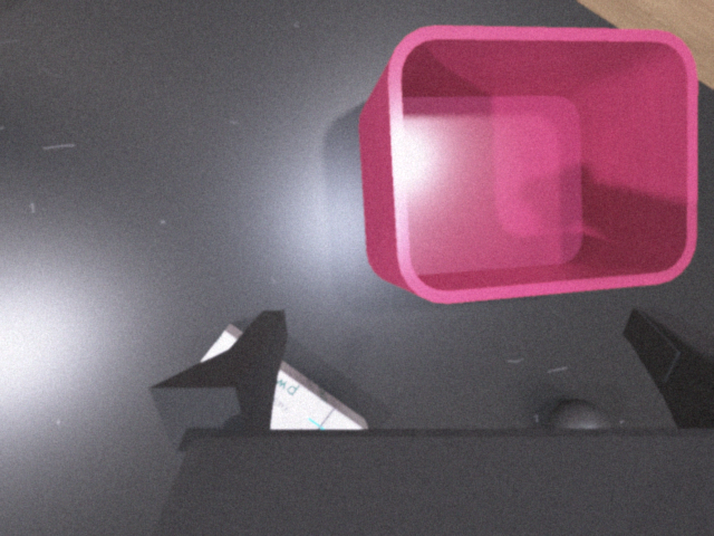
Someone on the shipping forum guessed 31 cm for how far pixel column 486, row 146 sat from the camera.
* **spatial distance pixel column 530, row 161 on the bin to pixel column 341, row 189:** 14.4 cm
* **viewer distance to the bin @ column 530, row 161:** 30.8 cm
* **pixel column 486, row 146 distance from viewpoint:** 30.2 cm
